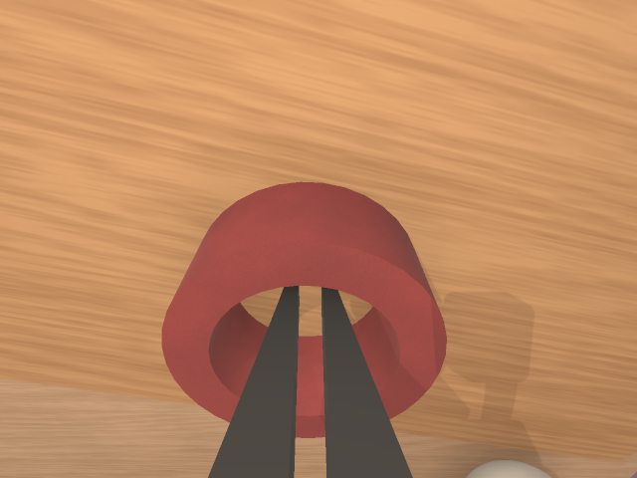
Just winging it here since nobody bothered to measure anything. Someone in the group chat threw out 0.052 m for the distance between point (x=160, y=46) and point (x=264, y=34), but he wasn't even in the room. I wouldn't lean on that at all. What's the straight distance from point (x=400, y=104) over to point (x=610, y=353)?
approx. 0.198 m

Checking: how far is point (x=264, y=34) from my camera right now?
approx. 0.128 m

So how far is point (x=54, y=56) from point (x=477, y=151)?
approx. 0.164 m

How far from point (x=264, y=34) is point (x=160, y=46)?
approx. 0.037 m

